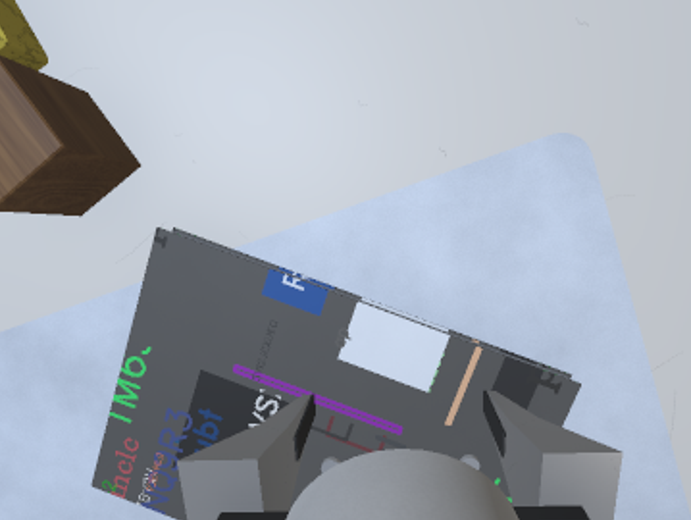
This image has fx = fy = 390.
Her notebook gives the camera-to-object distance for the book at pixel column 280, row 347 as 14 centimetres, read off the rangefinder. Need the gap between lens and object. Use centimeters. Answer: 14 centimetres.
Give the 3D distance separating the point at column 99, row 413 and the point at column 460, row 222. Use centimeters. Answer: Approx. 16.2 centimetres.
